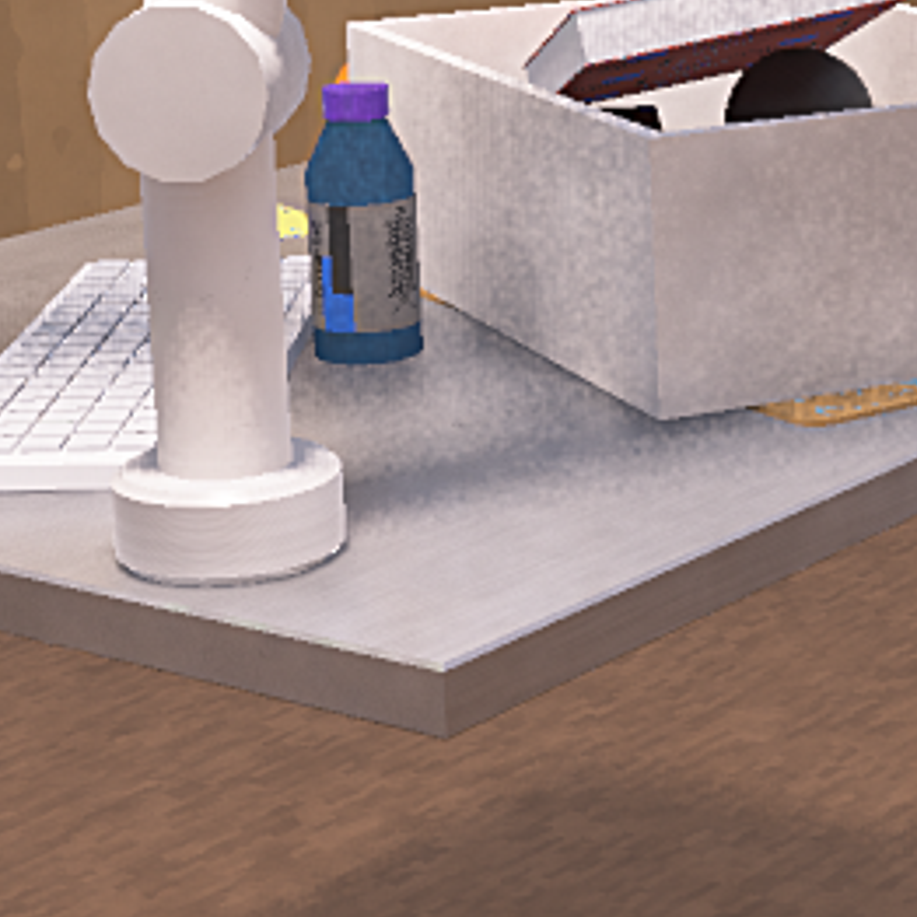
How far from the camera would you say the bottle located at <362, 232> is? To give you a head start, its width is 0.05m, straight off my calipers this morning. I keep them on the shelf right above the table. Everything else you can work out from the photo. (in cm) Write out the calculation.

True size = 5.0 cm, as given
Edge pixels: (310, 225), (415, 219)
Apparent size = √((415 - 310)² + (225 - 219)²) = 105 px
Focal length ≈ 3400 px
Distance from the camera = focal length × true size / apparent size = 3400 × 5.0 / 105 = 161.9 cm
